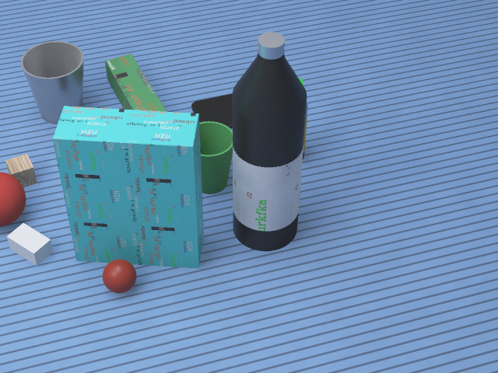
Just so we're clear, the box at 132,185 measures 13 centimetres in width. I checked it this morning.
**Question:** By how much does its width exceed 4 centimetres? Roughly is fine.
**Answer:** 9 centimetres

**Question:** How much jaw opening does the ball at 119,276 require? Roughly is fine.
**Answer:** 3 centimetres

